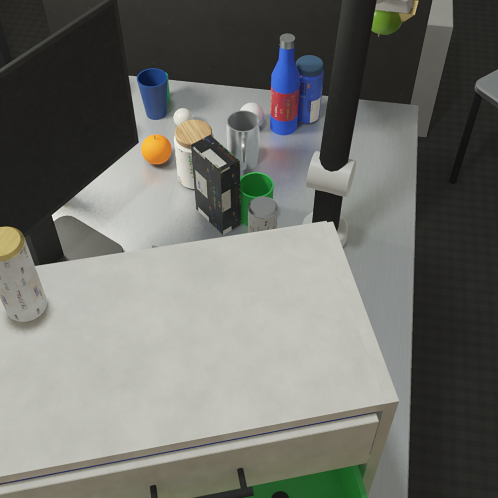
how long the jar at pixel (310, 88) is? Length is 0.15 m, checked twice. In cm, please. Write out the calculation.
True size = 15.0 cm (from the question)
Answer: 15.0 cm
